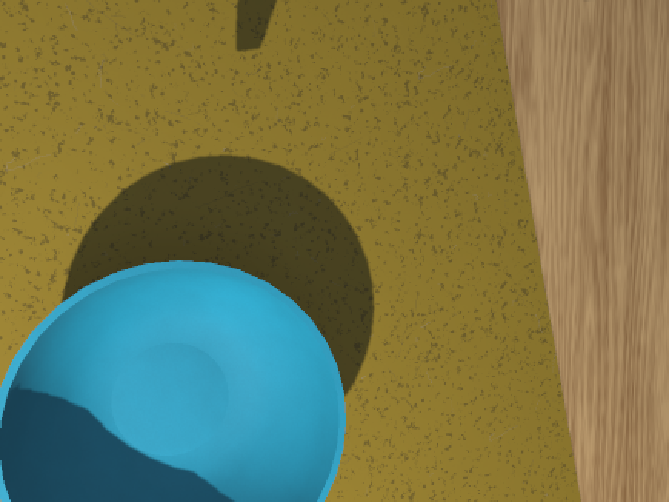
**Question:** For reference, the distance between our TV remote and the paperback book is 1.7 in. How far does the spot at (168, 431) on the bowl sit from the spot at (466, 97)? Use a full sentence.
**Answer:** In the real scene, the spot at (168, 431) on the bowl and the spot at (466, 97) are separated by 8.6 in, point to point.

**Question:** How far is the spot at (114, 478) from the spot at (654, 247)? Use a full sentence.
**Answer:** Between the spot at (114, 478) and the spot at (654, 247), the distance is 12.5 in.

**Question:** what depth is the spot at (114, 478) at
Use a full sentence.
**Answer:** The range from the camera to the spot at (114, 478) is 9.9 in.

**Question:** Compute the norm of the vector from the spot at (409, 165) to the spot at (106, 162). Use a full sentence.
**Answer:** The vector from the spot at (409, 165) to the spot at (106, 162) has a length of 5.7 in.

